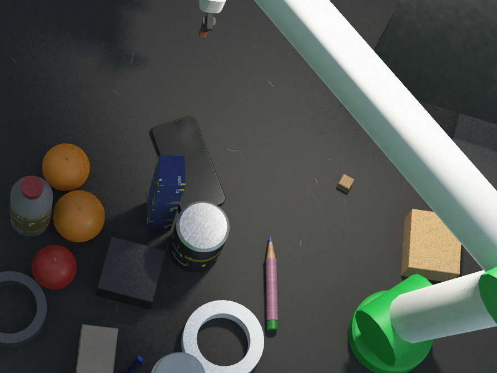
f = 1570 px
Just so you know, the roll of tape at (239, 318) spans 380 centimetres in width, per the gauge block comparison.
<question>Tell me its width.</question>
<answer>I think there's been a mix-up: it looks like 10 centimetres, not 380 centimetres.</answer>
